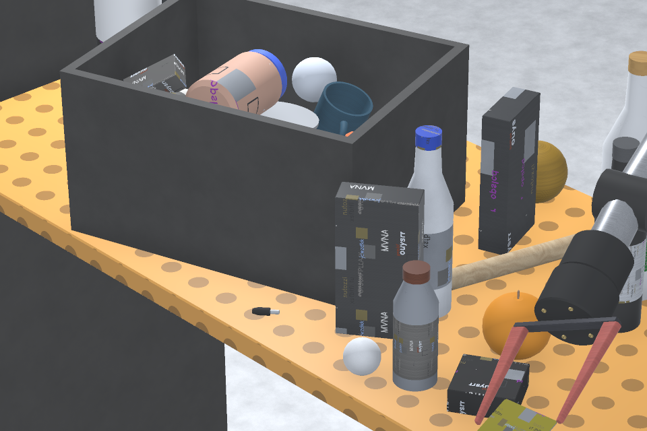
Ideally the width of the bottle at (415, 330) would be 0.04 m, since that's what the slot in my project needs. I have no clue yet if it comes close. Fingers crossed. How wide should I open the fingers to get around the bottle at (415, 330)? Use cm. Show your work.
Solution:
Depth: about 241.0 cm
Opposite edges: (392, 325), (438, 325)
Span in pixels = 438 - 392 = 46 px
Focal length: about 2210 px
Real span = depth * span in pixels / focal length = 241.0 * 46 / 2210 = 5.0 cm
